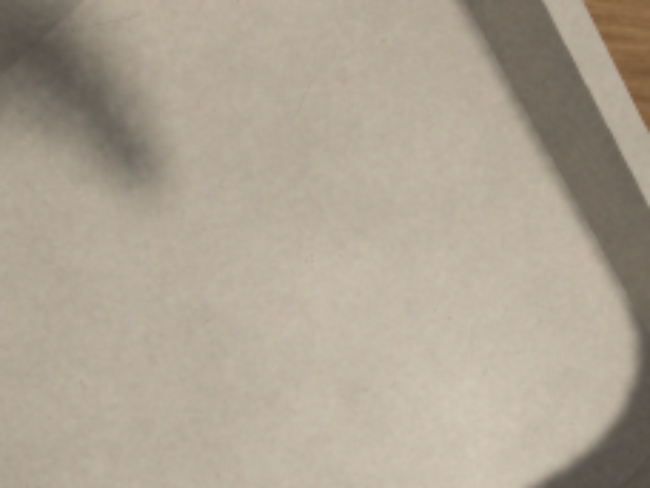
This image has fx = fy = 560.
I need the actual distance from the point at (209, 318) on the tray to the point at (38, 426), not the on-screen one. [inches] About 3 in
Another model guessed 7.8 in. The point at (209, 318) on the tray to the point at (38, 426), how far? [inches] About 3 in
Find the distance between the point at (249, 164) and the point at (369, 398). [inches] About 3.6 in
